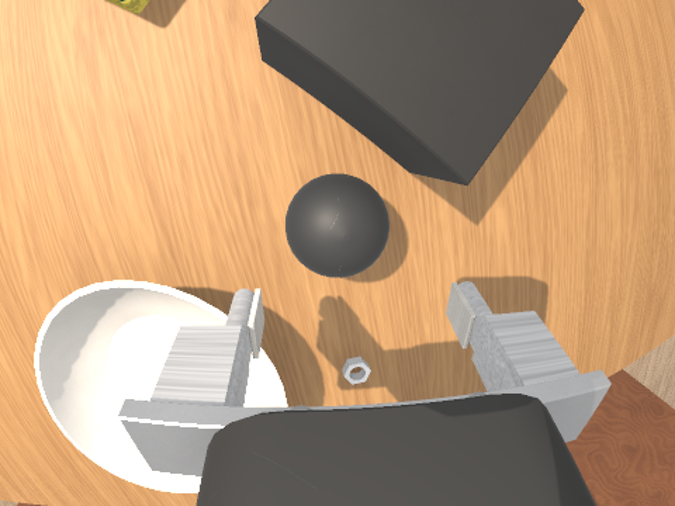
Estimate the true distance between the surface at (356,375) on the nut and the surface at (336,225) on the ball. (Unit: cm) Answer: 10.2
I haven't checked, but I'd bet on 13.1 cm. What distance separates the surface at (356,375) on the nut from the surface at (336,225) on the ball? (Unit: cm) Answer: 10.2
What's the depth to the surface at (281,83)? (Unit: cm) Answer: 15.4
